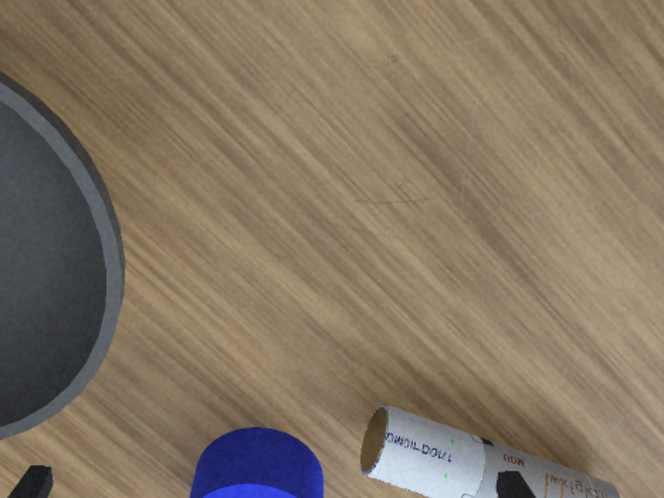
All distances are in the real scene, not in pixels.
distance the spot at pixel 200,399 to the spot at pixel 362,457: 1.8 in
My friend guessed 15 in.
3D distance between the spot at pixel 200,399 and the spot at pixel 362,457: 1.8 in
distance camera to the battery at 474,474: 7 in
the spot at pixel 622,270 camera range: 6.9 in
